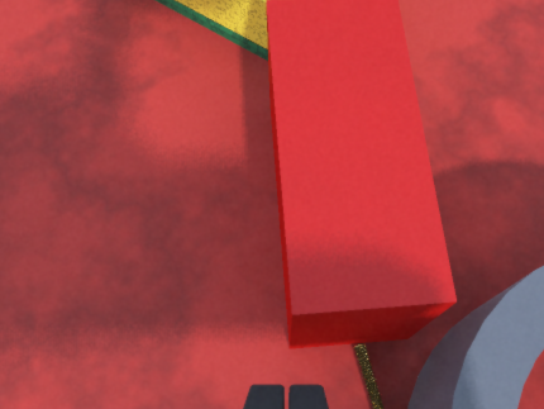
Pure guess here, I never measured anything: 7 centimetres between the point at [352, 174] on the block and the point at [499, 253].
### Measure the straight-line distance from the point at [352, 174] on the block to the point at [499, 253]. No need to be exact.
8 centimetres

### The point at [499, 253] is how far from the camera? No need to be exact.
18 centimetres

